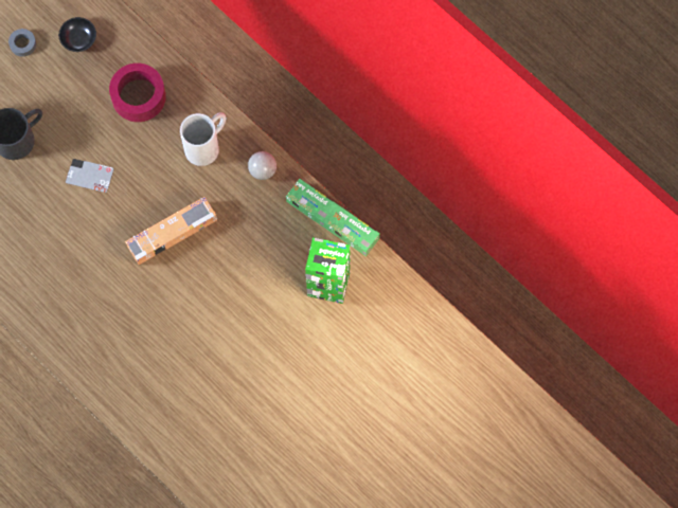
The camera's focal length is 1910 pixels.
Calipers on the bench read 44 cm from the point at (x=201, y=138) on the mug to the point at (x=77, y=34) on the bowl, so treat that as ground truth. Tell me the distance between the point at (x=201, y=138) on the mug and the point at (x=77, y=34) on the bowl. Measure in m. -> 0.44 m
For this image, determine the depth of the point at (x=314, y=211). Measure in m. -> 4.81 m
